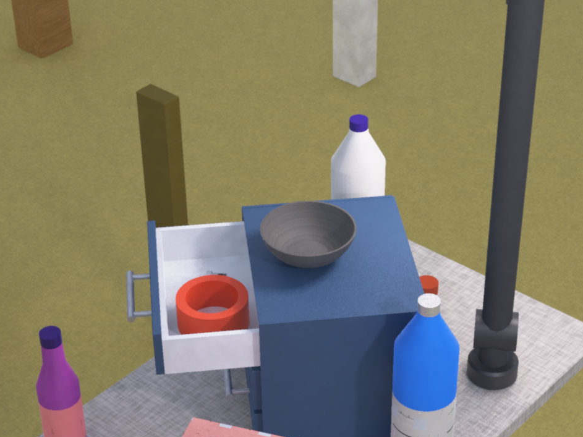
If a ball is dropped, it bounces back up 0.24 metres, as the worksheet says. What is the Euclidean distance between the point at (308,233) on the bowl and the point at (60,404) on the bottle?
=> approx. 0.43 metres
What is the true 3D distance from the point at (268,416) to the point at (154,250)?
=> approx. 0.3 metres
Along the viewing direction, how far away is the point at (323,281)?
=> approx. 1.96 metres
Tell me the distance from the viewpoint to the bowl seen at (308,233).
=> approx. 2.04 metres
